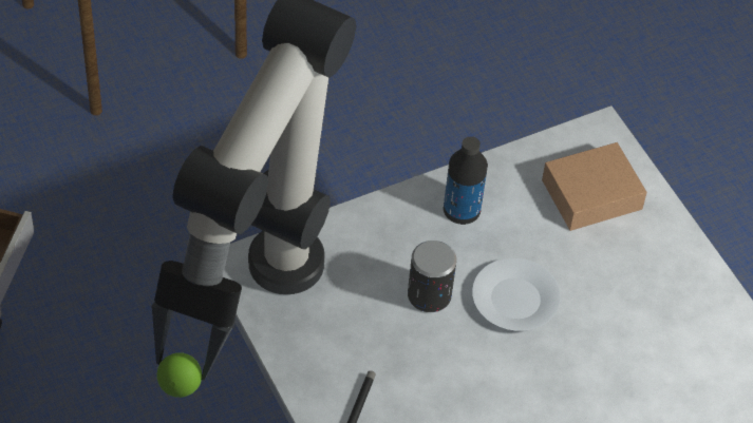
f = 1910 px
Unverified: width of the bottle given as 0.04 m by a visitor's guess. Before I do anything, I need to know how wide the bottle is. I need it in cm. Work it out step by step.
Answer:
Distance from the camera: about 320.1 cm
Edges: (446, 177), (484, 182)
Span in pixels = sqrt((484 - 446)^2 + (182 - 177)^2) = 38 px
True span = distance from the camera * span in pixels / focal length = 320.1 * 38 / 1910 = 6.4 cm
